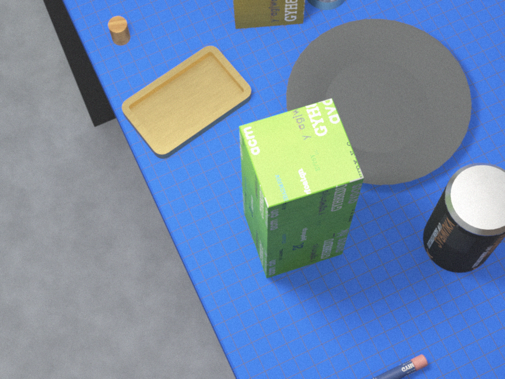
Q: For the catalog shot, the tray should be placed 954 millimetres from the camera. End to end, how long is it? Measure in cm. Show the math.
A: Distance ≈ 92.6 cm
Endpoints: (138, 134), (234, 68)
Apparent span = sqrt((234 - 138)^2 + (134 - 68)^2) = 116 px
Focal length ≈ 910 px
True span = distance * apparent span / focal length = 92.6 * 116 / 910 = 11.8 cm
